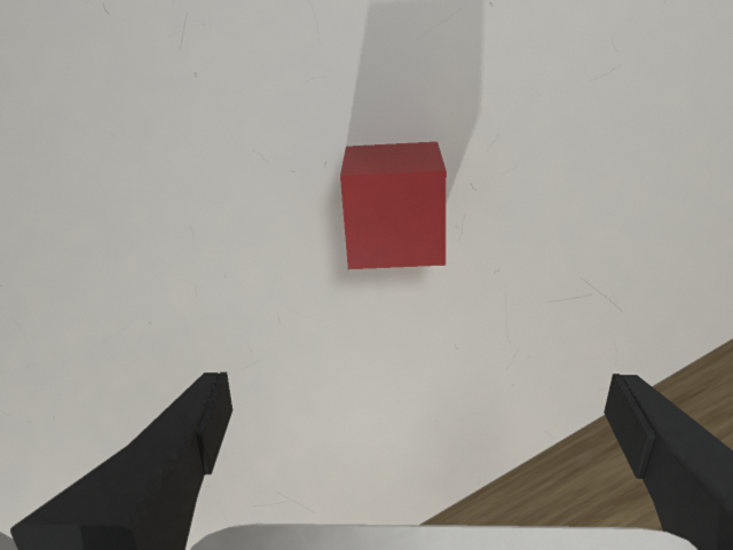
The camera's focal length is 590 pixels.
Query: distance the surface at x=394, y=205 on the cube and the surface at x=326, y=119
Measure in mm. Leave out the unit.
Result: 63
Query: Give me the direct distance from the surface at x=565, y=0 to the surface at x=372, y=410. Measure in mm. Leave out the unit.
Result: 255
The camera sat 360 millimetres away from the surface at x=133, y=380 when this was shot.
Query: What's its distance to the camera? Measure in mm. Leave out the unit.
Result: 360
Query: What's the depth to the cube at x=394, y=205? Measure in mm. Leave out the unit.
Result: 254
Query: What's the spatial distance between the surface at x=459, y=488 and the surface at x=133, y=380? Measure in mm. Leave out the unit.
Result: 223
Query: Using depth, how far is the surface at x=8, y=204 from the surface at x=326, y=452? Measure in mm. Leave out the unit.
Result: 234
